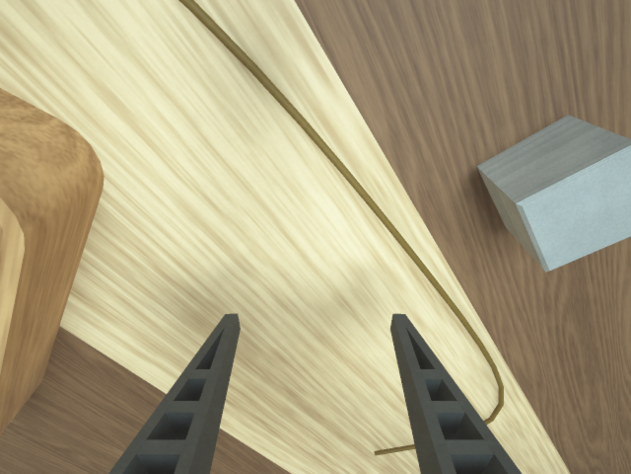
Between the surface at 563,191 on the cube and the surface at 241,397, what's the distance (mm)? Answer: approx 233 millimetres
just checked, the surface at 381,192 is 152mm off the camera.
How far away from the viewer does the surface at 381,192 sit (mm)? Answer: Depth: 152 millimetres.
